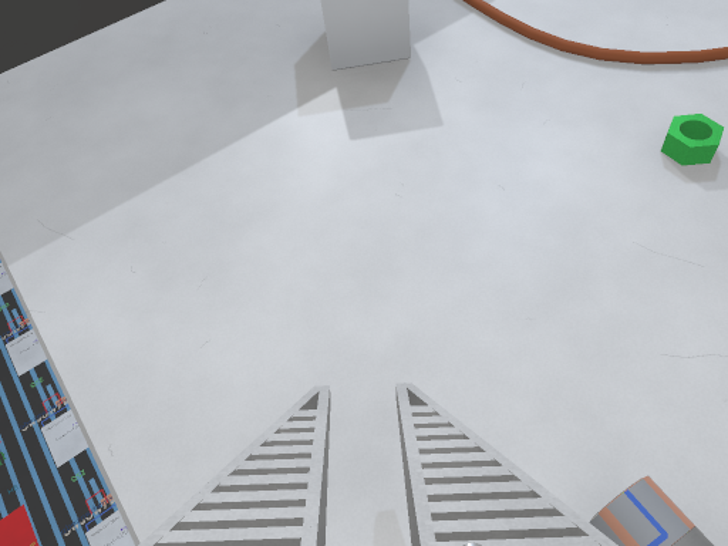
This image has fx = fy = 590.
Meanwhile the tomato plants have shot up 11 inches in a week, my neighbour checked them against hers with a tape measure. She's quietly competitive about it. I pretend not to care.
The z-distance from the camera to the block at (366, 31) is 11 inches.
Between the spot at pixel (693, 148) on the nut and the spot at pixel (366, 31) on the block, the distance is 6 inches.
